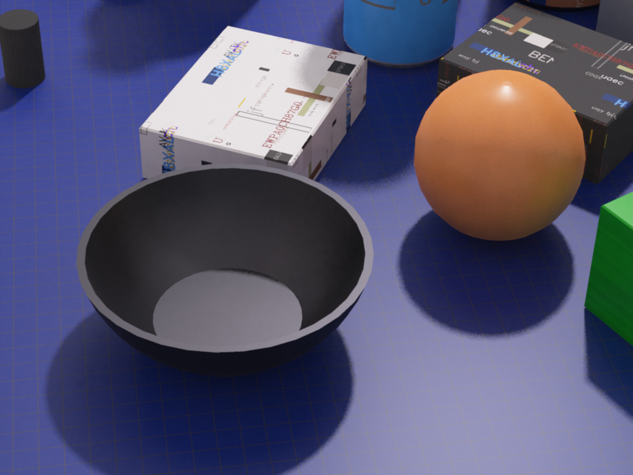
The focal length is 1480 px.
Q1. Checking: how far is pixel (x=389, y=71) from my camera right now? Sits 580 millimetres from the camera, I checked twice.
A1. 580 millimetres

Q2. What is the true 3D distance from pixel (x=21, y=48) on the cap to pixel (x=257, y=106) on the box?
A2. 100 millimetres

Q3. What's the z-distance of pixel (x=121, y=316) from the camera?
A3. 448 millimetres

